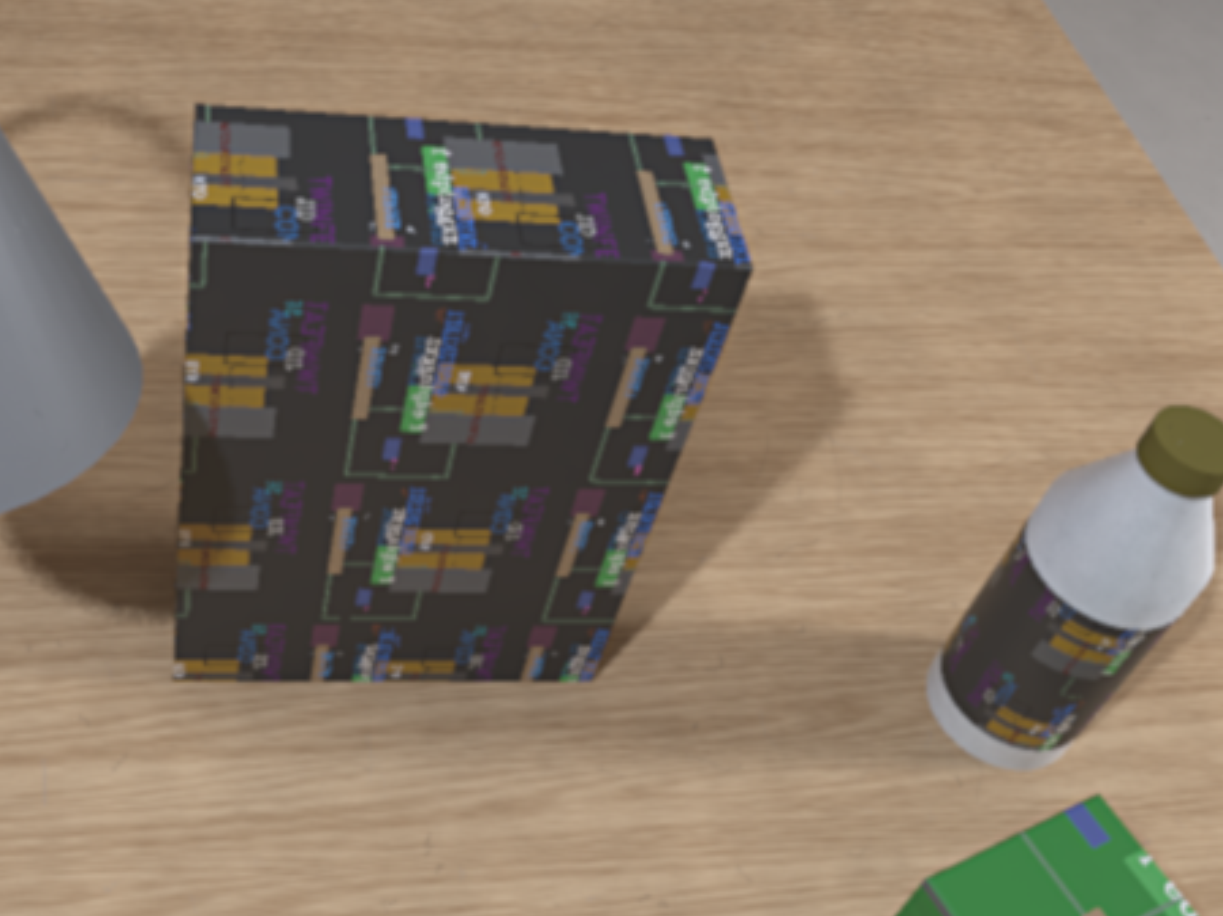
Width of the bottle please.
2.3 inches
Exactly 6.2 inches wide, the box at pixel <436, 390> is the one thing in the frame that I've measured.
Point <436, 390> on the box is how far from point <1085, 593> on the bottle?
9.4 inches
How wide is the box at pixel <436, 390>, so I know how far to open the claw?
6.2 inches
